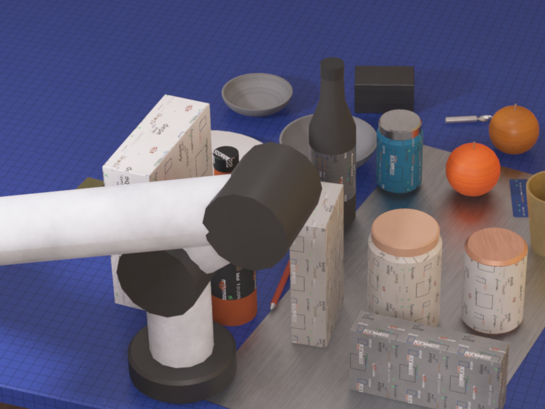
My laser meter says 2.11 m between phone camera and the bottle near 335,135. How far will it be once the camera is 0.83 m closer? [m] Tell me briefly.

Going by the figure you gave, it's 1.28 m.

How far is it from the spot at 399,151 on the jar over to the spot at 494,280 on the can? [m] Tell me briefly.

Straight line: 0.29 m.

